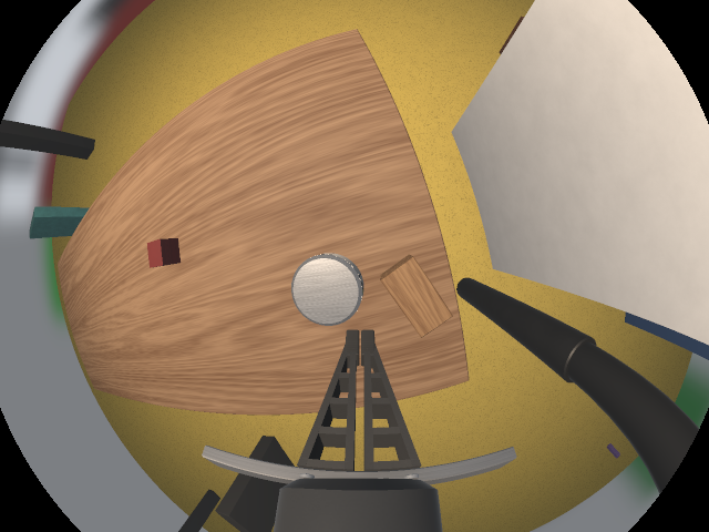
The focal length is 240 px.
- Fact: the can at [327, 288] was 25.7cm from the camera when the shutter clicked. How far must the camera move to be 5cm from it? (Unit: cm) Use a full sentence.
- Going by the figure you gave, it's 20.7cm.
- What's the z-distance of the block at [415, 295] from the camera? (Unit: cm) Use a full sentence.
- In camera coordinates, the block at [415, 295] has a depth of 23.7cm.
